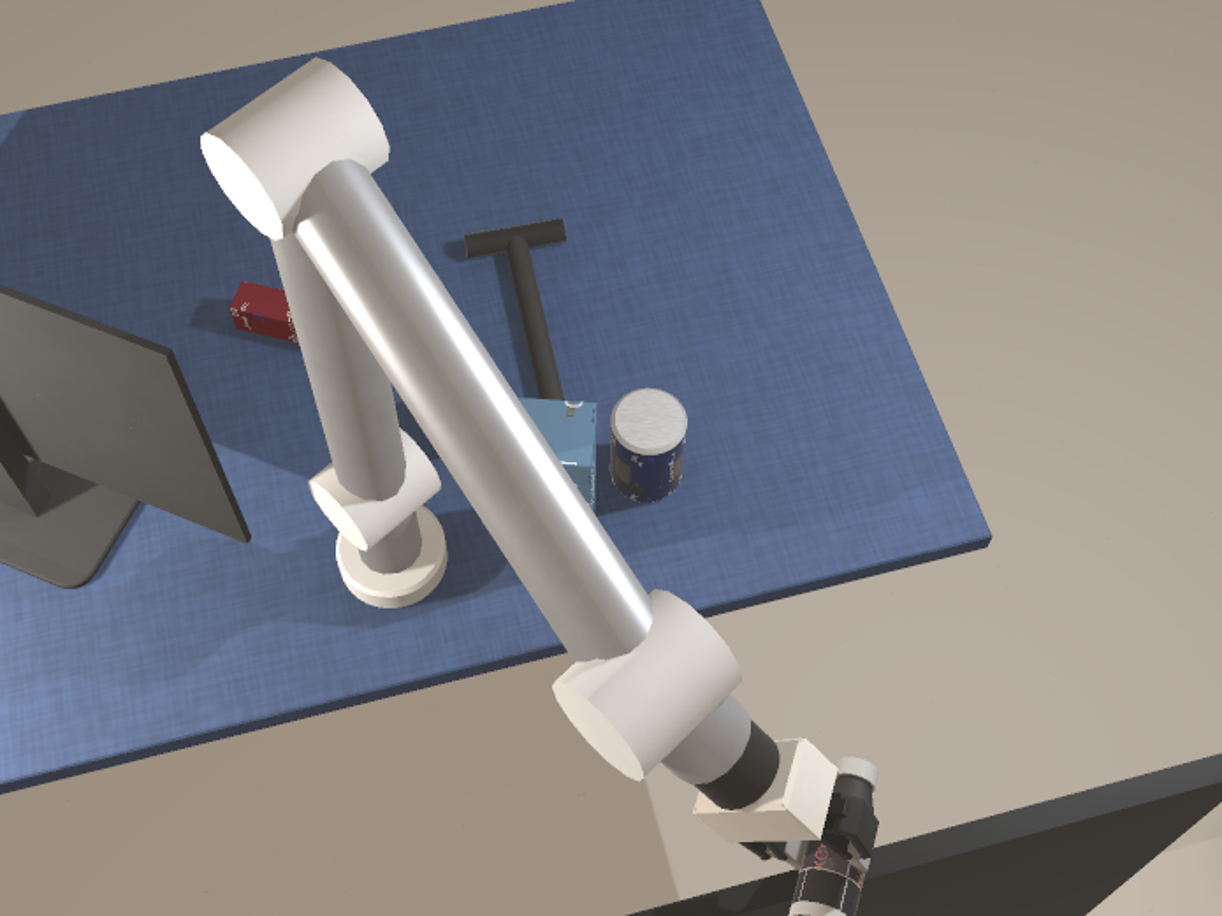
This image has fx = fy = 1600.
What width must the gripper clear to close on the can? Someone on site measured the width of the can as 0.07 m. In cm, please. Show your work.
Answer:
Actual size ≈ 7.0 cm (from the question)
So the width is 7.0 cm.
